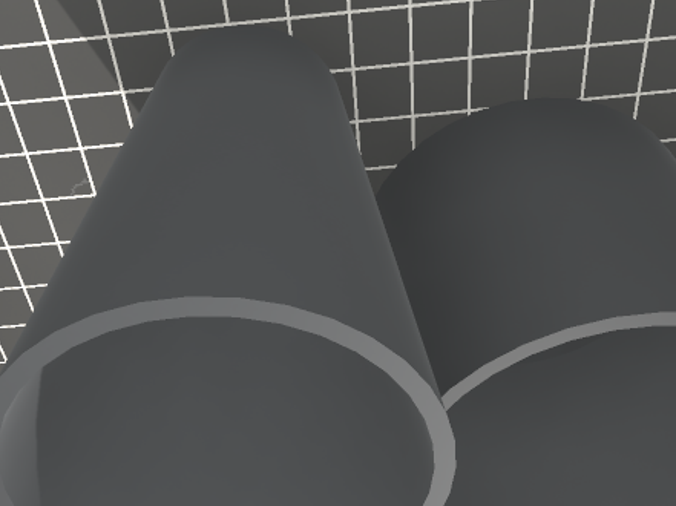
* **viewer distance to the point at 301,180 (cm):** 12.7
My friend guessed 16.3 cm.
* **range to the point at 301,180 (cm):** 12.7
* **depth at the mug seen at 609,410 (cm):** 22.8
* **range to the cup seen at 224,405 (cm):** 16
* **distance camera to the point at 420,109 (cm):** 20.4
